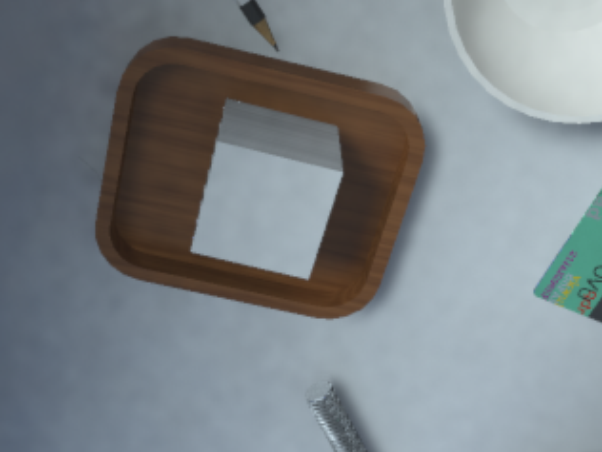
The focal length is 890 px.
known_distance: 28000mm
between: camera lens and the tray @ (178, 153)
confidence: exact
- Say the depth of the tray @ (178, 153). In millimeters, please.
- I think there's been a mix-up: it looks like 411mm, not 28000mm.
